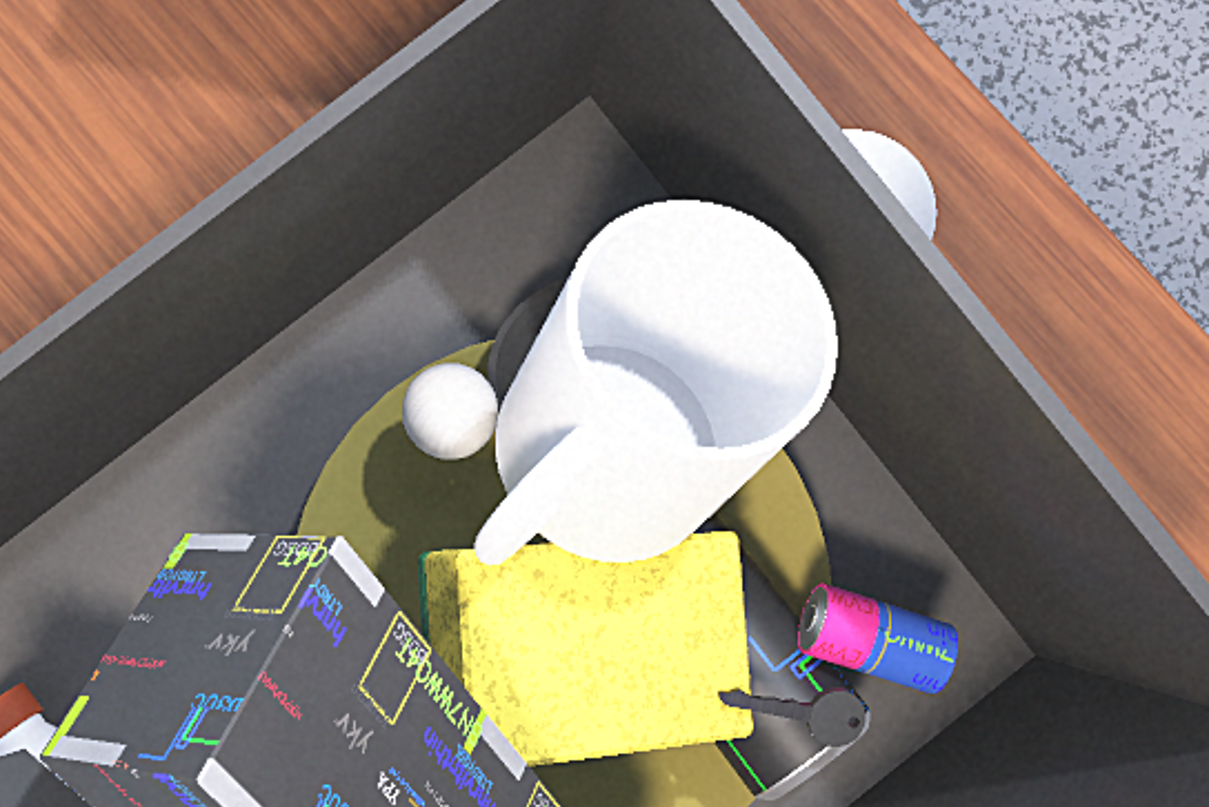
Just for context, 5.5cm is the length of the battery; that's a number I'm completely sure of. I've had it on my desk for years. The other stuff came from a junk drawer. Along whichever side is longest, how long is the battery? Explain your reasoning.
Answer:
Real size ≈ 5.5 cm (given)
No estimate is needed, so the answer is 5.5 cm.
